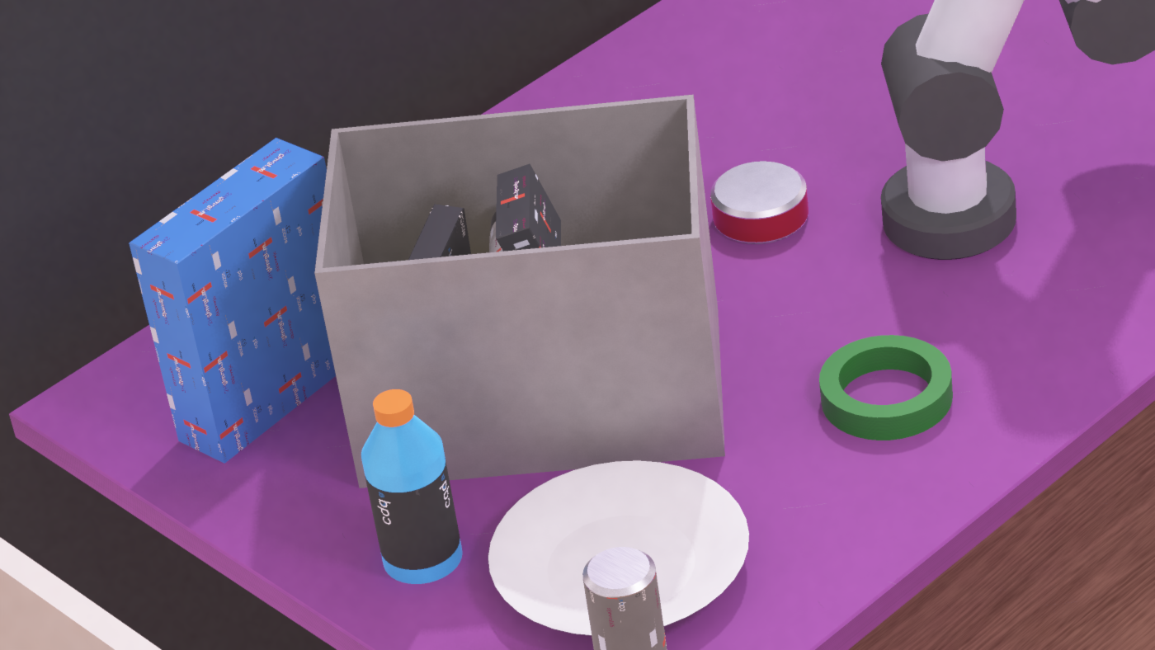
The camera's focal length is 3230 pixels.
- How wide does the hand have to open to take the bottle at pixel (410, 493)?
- 0.06m
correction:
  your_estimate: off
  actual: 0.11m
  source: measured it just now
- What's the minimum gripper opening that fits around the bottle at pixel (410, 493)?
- 0.11m
